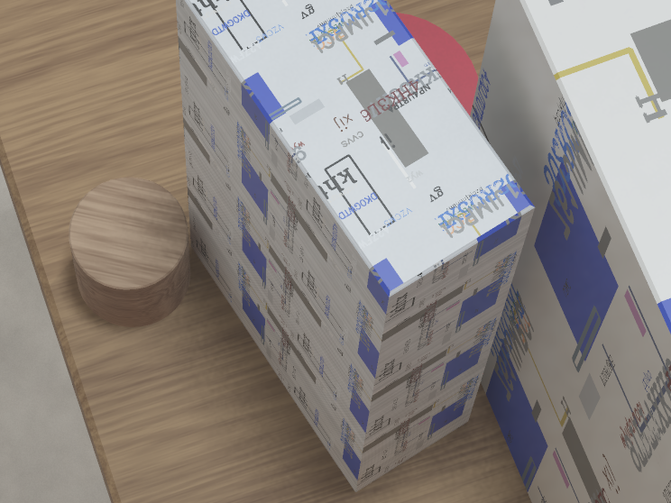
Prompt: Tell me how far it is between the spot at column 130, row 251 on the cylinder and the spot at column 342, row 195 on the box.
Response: About 0.157 metres

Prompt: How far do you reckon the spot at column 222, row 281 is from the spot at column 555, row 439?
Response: About 0.116 metres

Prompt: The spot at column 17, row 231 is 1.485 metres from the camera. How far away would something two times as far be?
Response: 2.97 metres

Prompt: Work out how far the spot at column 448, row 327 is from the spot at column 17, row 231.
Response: About 0.952 metres

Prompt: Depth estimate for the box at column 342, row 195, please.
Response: About 0.507 metres

